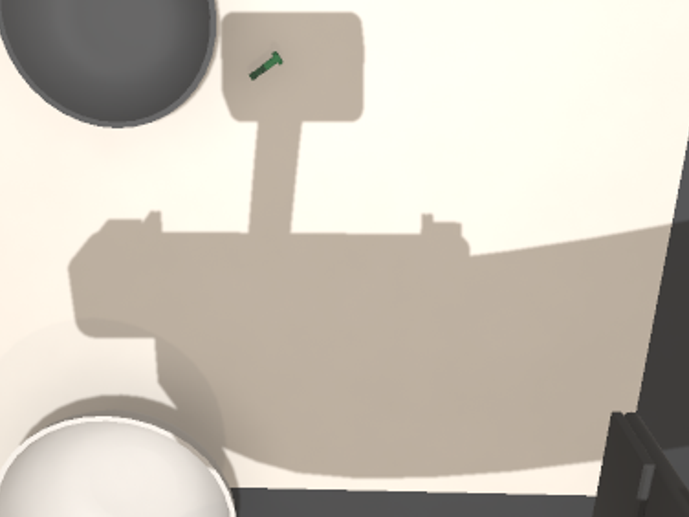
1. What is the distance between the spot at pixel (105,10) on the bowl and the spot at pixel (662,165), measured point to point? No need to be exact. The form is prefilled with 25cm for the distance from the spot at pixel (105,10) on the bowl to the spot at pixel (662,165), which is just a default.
31cm.
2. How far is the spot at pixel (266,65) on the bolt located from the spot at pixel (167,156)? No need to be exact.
7cm.
